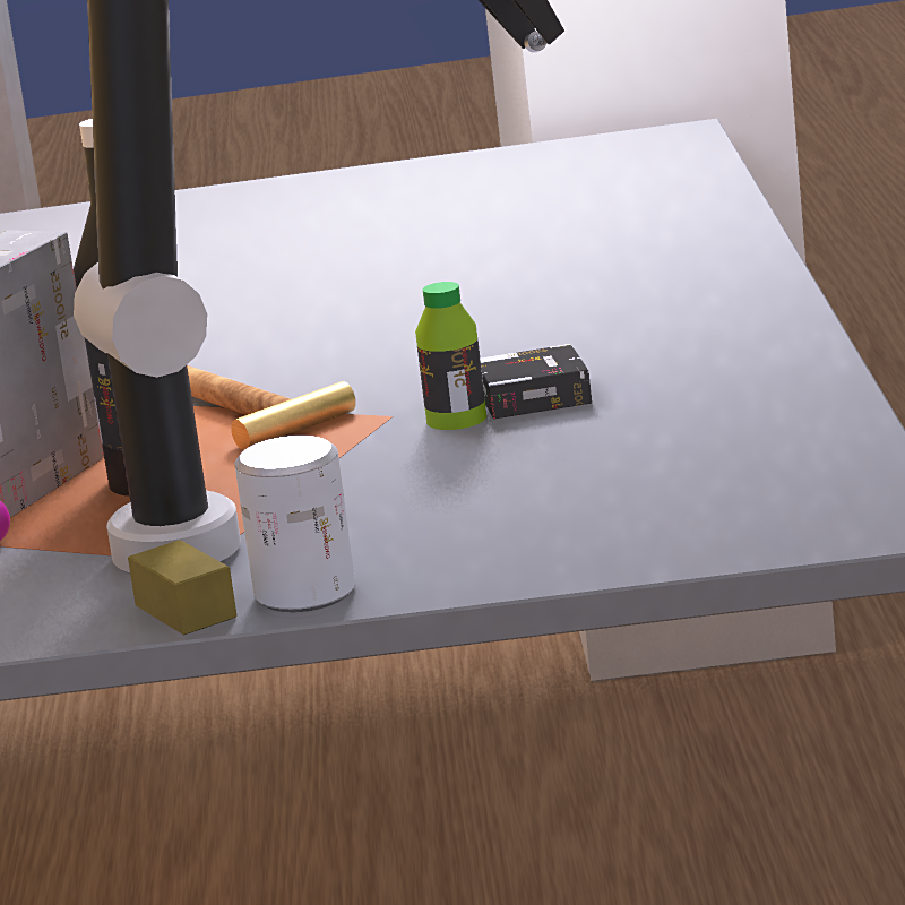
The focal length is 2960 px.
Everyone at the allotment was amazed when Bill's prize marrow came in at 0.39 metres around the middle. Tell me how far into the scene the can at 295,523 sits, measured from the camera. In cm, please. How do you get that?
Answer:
True size ≈ 7.3 cm
Edge pixels: (244, 530), (346, 517)
Size in the image = √((346 − 244)² + (530 − 517)²) = 103 px
Distance = focal length × true size ÷ size in the image = 2960 × 7.3 ÷ 103 = 209.8 cm
